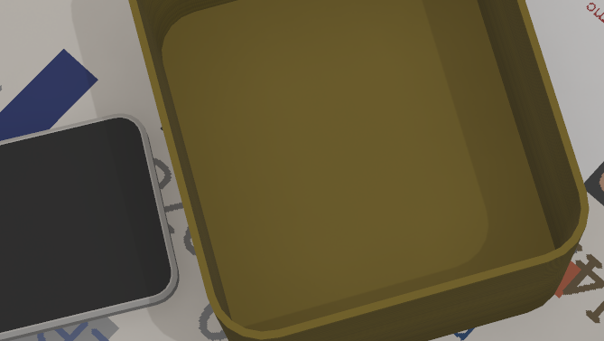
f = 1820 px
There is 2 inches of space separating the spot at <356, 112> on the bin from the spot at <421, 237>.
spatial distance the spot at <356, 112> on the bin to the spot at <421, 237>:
2 inches
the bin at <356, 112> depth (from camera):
25 inches
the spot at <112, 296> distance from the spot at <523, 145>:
6 inches
